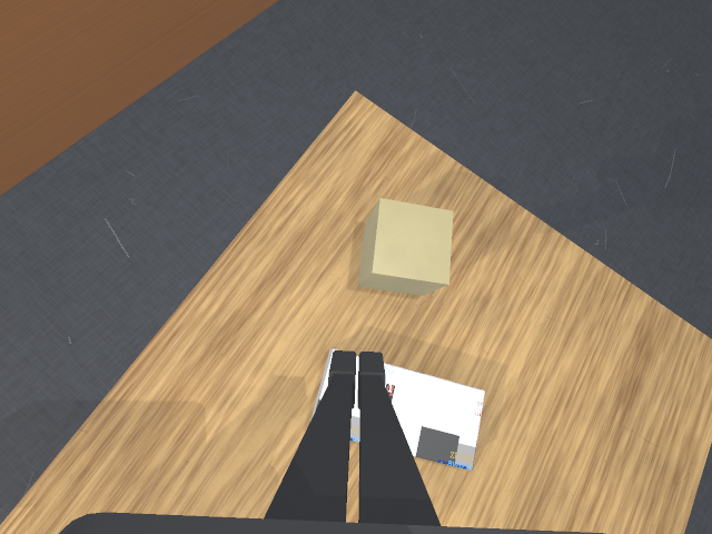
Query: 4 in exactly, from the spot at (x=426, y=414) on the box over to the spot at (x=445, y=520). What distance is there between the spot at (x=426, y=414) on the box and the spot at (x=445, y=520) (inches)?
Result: 4 in.
